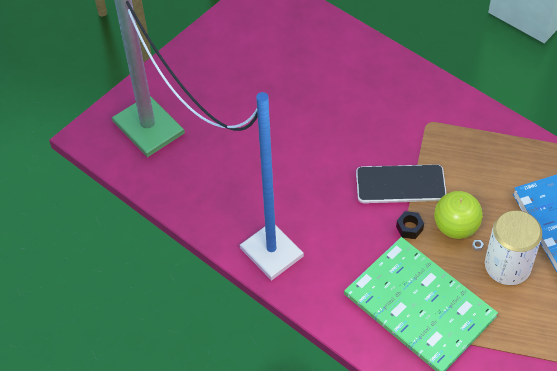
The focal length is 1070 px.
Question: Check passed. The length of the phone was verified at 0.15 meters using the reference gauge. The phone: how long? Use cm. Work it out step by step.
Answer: True span = 15.0 cm (your figure)
There's nothing to calculate: the length is 15.0 cm.
